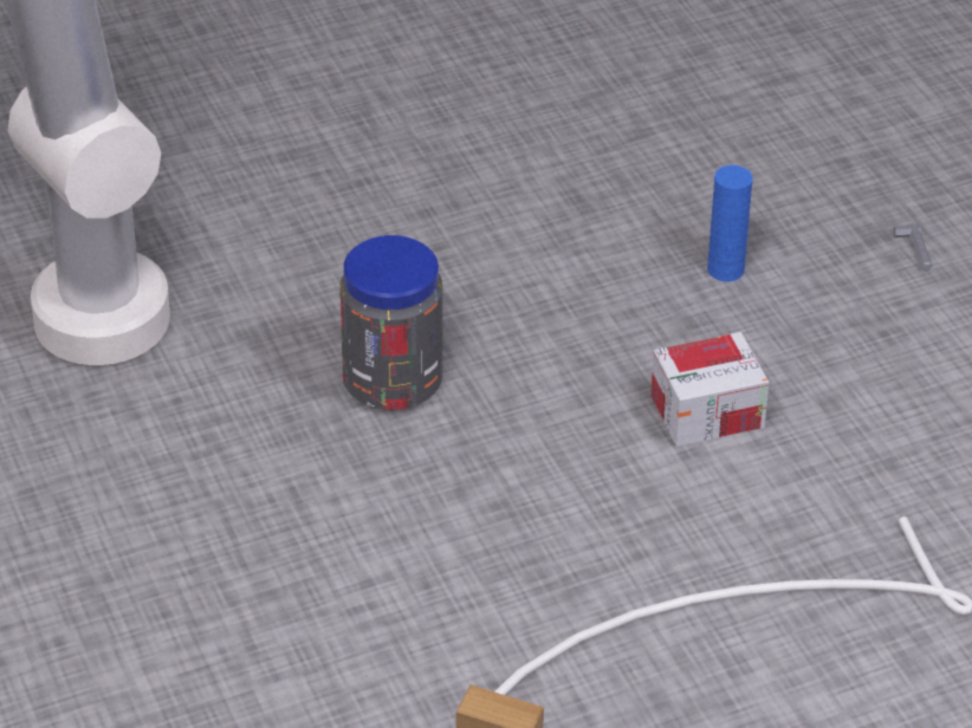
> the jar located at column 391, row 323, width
Roughly 0.07 metres.
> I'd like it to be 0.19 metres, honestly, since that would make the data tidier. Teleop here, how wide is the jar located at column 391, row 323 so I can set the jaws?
Something like 0.07 metres.
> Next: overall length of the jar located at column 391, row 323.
I'd put the jar located at column 391, row 323 at 0.12 metres.
